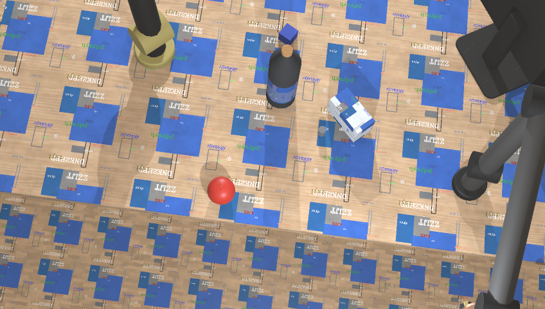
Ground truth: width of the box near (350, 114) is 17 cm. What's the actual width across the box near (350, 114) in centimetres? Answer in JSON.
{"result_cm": 17}
